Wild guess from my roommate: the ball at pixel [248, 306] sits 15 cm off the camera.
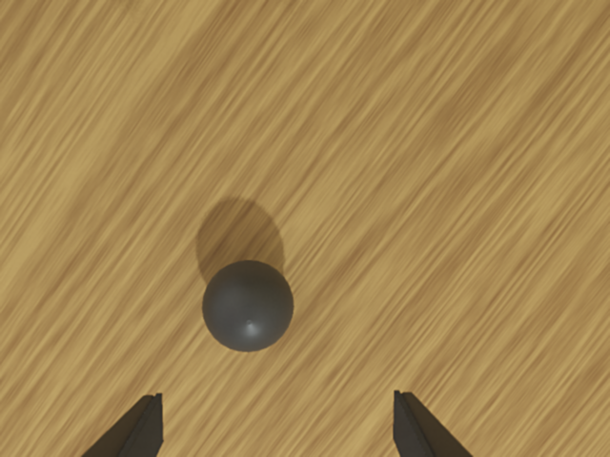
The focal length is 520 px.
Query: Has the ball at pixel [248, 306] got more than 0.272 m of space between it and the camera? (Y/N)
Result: N
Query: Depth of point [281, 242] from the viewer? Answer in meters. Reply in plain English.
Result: Point [281, 242] sits 0.244 m from the camera.
